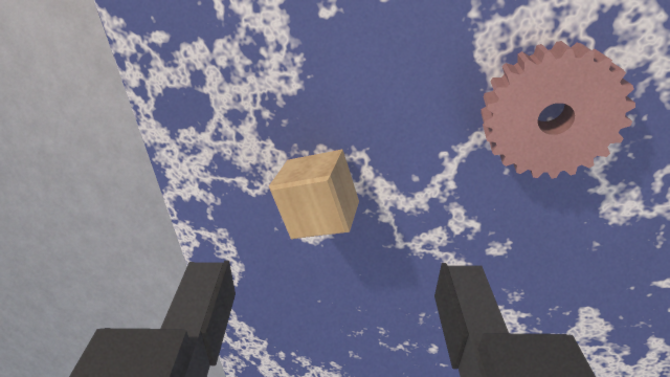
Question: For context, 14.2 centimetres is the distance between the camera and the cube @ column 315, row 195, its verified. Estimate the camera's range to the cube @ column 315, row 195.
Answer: 14.2 centimetres

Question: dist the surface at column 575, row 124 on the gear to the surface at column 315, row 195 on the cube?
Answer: approx. 8.5 centimetres

